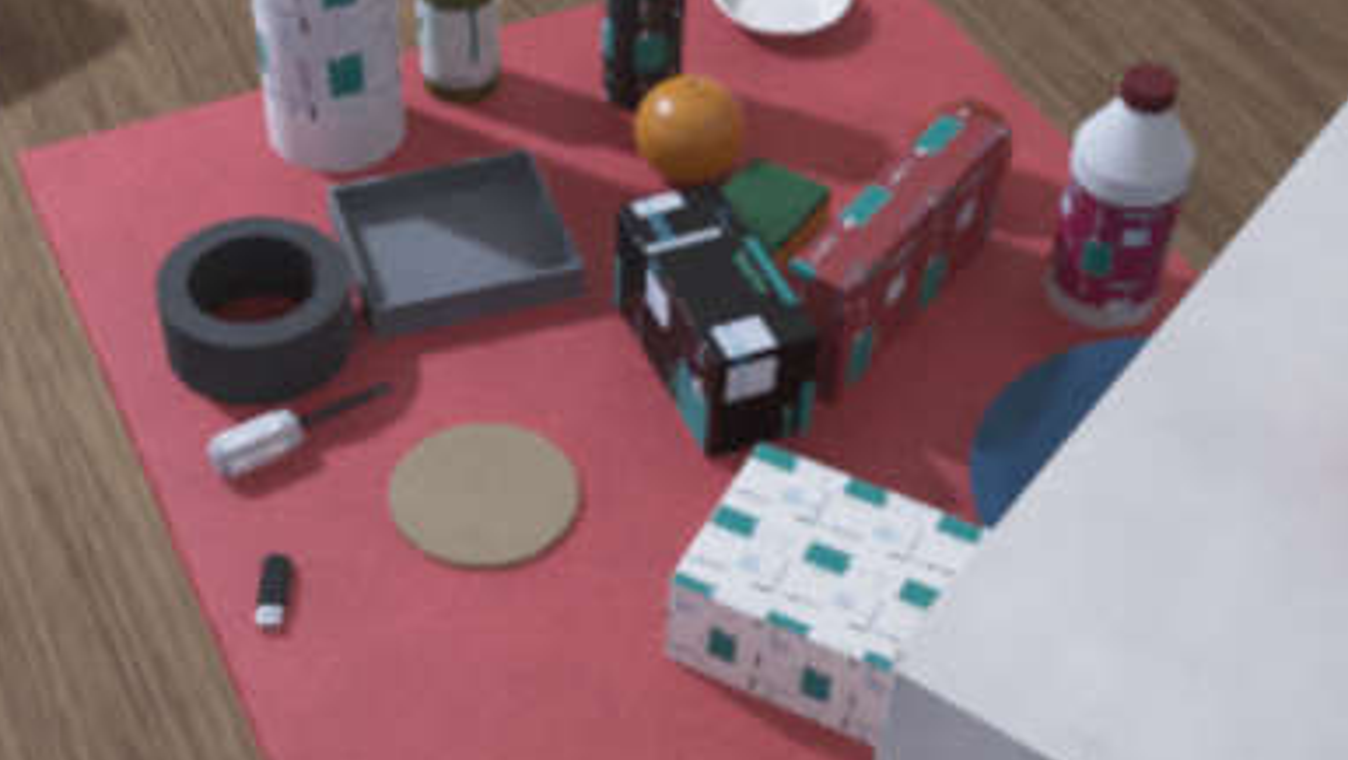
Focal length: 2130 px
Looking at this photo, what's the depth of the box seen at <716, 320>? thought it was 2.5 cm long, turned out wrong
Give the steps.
Real size ≈ 15.6 cm
Opposite edges: (648, 202), (787, 437)
Apparent size = √((787 − 648)² + (437 − 202)²) = 273 px
Depth = focal length × real size / apparent size = 2130 × 15.6 / 273 = 121.7 cm
